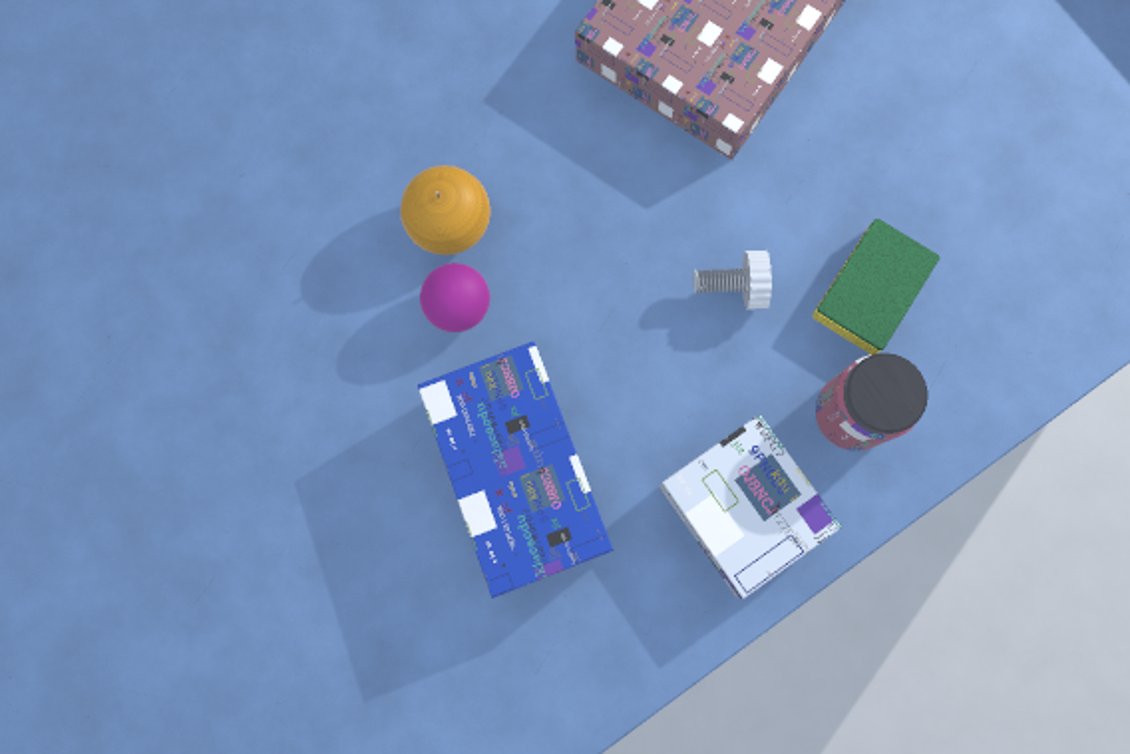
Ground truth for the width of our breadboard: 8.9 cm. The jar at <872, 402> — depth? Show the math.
True span ≈ 5.8 cm
Opposite edges: (852, 365), (889, 438)
Apparent span = √((889 − 852)² + (438 − 365)²) = 82 px
Focal length ≈ 1030 px
Depth = focal length × true span ÷ apparent span = 1030 × 5.8 ÷ 82 = 72.9 cm
